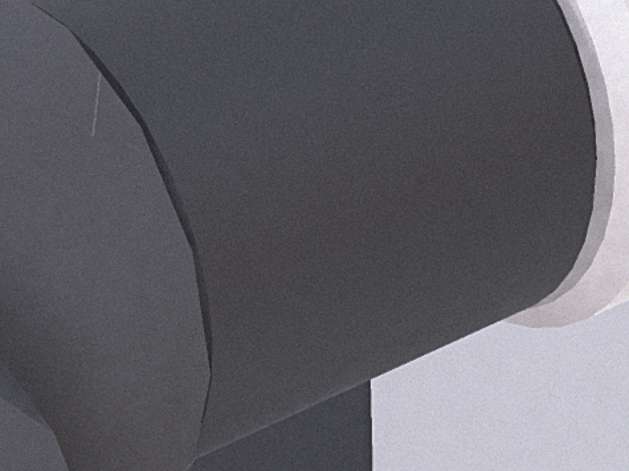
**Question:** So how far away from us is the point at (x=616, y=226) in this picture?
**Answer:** Its depth is about 50.8 centimetres.

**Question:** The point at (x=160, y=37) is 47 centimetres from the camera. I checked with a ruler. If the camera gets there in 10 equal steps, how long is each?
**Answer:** That would be 4.7 centimetres.

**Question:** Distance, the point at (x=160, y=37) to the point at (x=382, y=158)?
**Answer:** I get 3.3 centimetres.

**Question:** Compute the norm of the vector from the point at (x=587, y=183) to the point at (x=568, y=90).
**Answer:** Straight line: 1.4 centimetres.

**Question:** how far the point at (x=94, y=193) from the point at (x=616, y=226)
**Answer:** 8.8 centimetres

